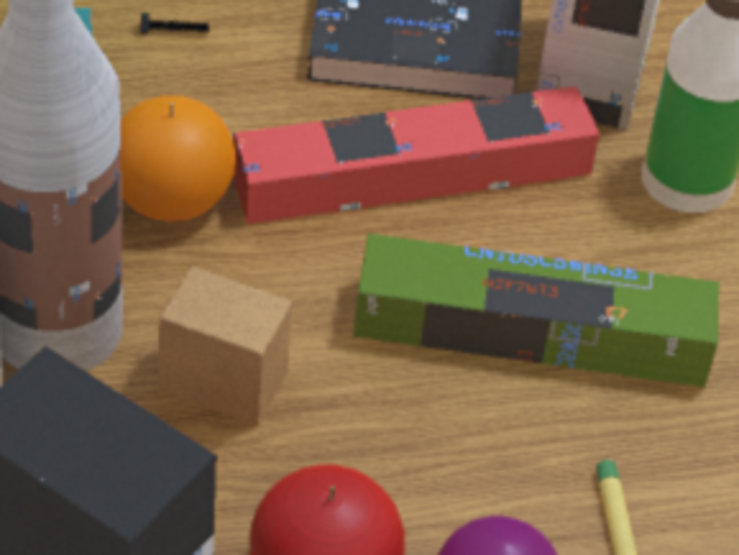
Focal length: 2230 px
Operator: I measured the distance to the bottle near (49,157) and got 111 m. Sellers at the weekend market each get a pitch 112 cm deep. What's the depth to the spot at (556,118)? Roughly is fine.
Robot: around 136 cm
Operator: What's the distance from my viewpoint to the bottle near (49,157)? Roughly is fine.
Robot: It looks closer to 111 cm, so I'd double-check that 111 m.
